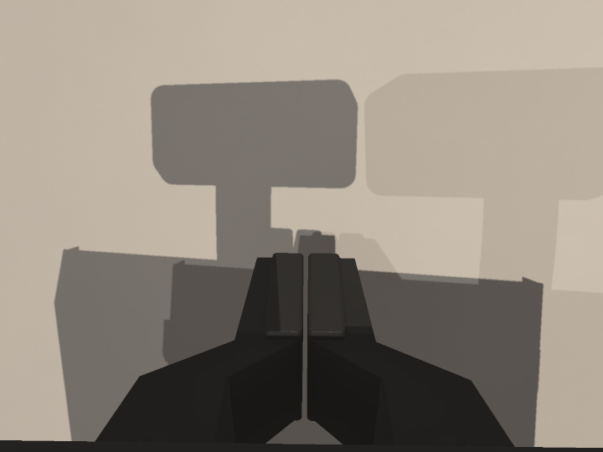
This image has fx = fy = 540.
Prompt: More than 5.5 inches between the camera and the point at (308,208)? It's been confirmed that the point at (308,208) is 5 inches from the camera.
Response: Nope

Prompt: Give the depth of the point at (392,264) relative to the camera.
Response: It's 4.9 inches away.

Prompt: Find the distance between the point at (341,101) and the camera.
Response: The camera is 4.7 inches from the point at (341,101).

